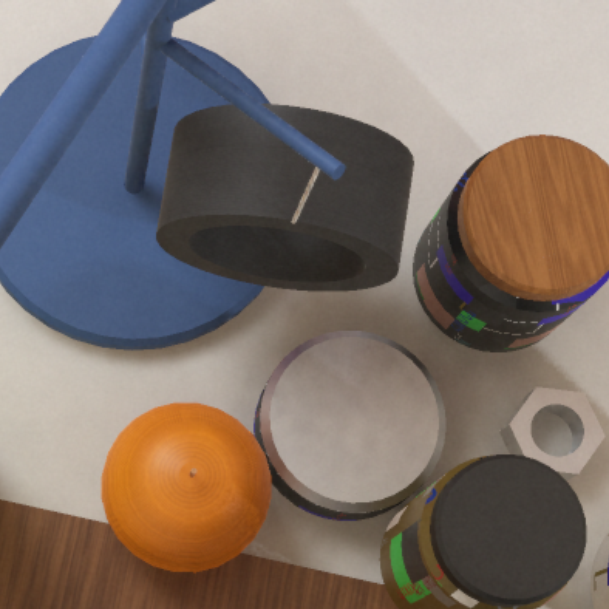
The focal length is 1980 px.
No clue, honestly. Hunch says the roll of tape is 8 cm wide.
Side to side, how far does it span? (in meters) 0.101 m
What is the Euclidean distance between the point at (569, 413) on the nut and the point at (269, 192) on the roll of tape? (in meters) 0.22 m
